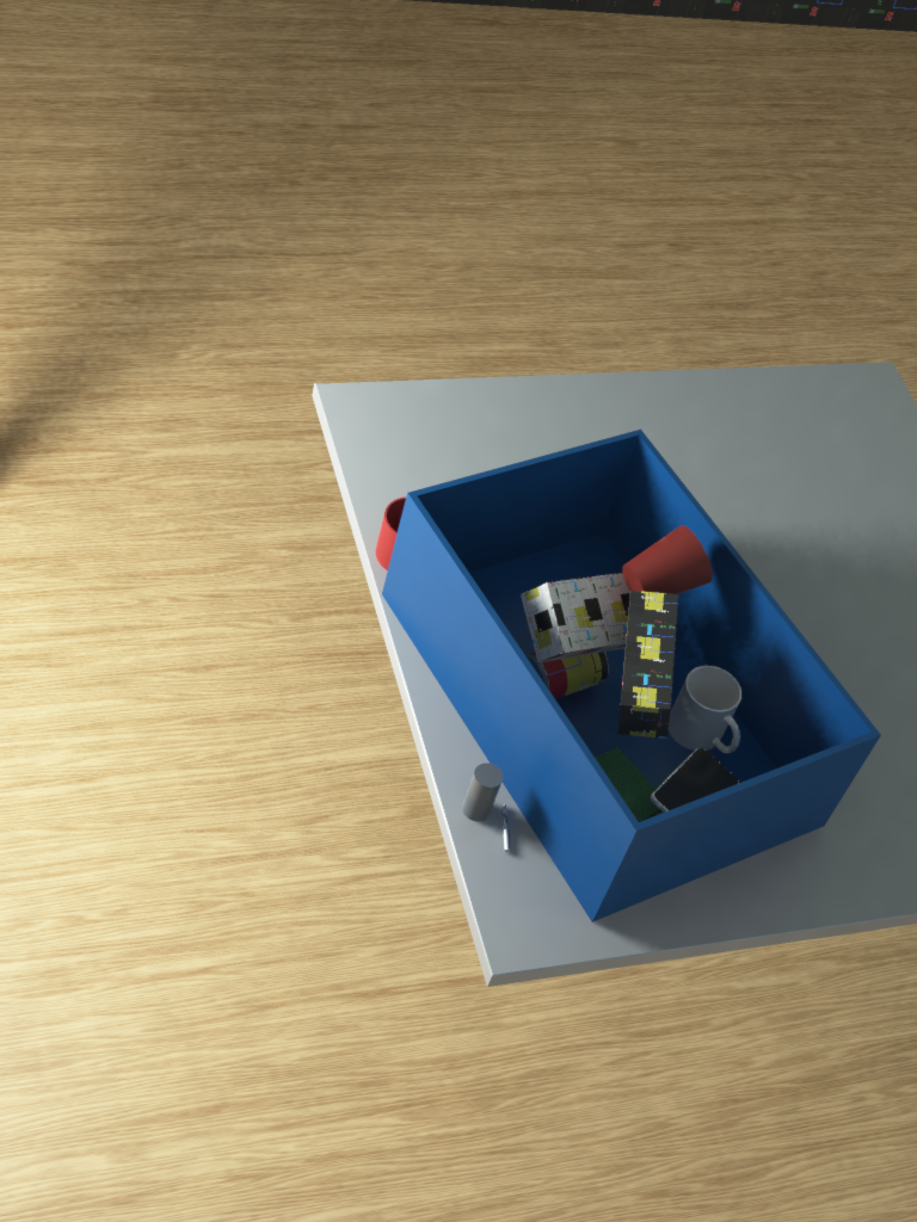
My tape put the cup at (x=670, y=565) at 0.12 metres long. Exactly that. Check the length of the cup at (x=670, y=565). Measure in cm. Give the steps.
True size = 12.0 cm (your figure)
There's nothing to calculate: the length is 12.0 cm.
